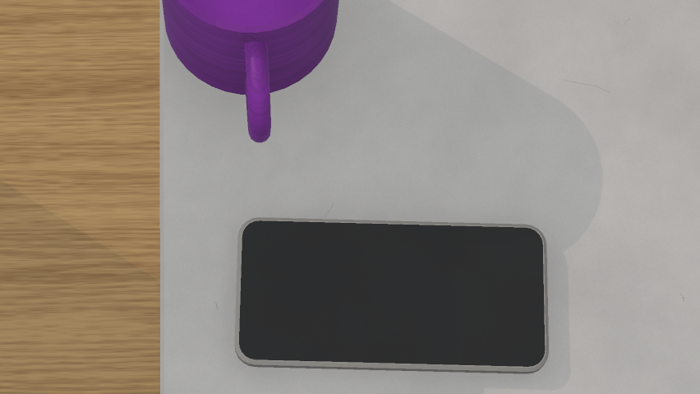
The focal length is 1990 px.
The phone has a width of 3 inches.
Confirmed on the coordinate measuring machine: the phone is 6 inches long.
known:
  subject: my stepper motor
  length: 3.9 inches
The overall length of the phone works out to 6 inches.
